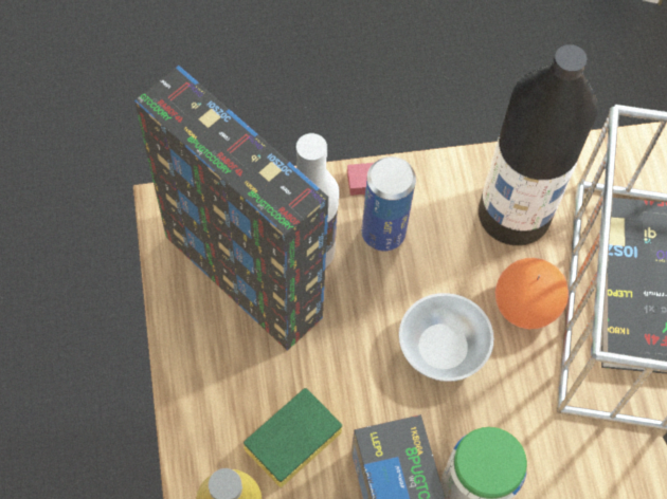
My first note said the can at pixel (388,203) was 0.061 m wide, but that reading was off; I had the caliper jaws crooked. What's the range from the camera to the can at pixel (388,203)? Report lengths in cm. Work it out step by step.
True size ≈ 5.1 cm
Opposite edges: (364, 200), (410, 207)
Apparent size = sqrt((410 - 364)^2 + (207 - 200)^2) = 47 px
Focal length ≈ 1170 px
Depth = focal length * true size / apparent size = 1170 * 5.1 / 47 = 127.0 cm
